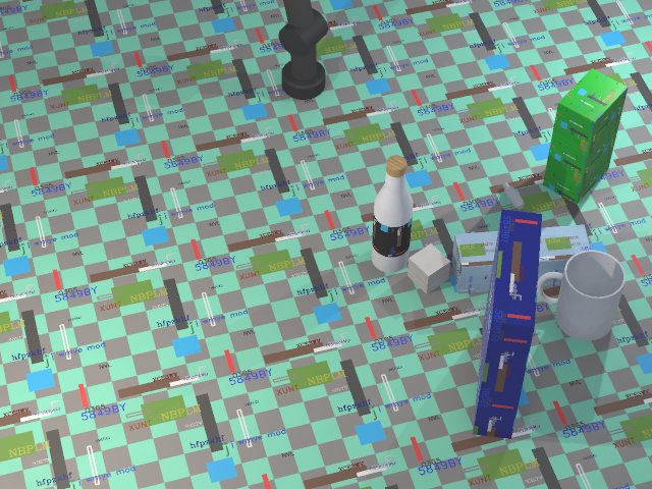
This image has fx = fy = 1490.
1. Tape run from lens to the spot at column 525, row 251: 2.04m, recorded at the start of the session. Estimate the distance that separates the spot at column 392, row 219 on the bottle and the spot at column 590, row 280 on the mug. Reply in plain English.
I get 0.33m.
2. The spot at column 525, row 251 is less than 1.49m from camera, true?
Nope
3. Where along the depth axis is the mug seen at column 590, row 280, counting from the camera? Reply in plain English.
2.32m from the camera.
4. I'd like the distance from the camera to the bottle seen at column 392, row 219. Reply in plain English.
The depth is 2.27m.
